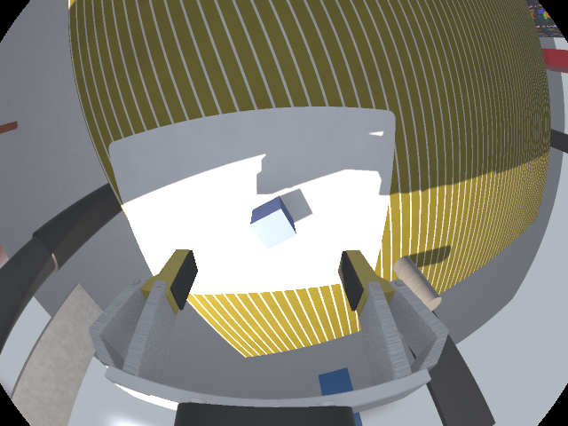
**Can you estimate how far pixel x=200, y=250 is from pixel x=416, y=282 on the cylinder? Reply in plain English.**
Approximately 0.262 m.

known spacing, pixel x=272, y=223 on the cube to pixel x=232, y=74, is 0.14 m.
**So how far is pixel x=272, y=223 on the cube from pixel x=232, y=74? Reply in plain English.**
From what you told me, 0.14 m.

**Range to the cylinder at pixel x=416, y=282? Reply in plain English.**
The depth is 0.212 m.

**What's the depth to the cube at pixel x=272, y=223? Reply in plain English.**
That's 0.182 m.

